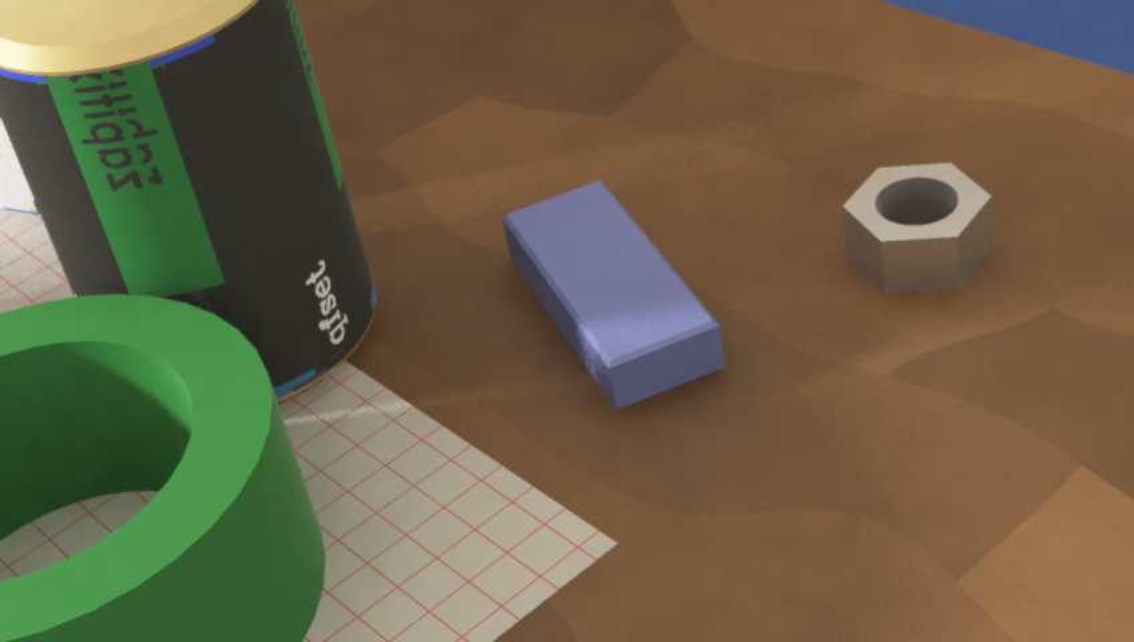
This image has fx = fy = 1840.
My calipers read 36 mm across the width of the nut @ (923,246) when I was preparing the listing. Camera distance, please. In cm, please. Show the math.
Real span ~ 3.6 cm (your figure)
Opposite edges: (846, 233), (991, 223)
Span in the image = sqrt((991 - 846)**2 + (233 - 223)**2) = 145 px
Depth = focal length * real span / span in the image = 1840 * 3.6 / 145 = 45.7 cm
